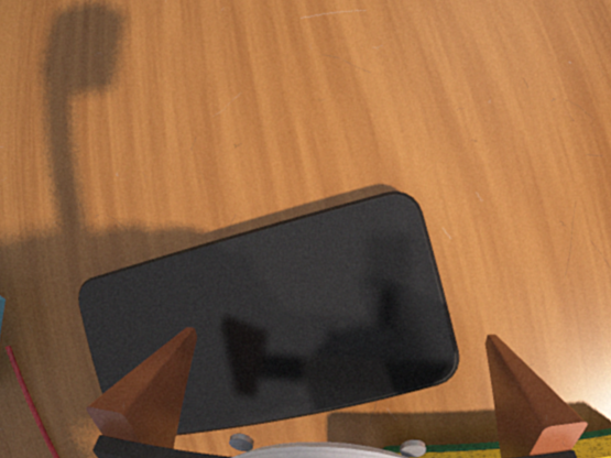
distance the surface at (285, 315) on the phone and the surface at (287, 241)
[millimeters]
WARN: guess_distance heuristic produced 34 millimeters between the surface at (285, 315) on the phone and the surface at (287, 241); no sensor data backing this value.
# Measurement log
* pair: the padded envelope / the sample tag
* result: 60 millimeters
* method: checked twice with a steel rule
26 millimeters
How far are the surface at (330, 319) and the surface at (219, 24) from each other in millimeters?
132 millimeters
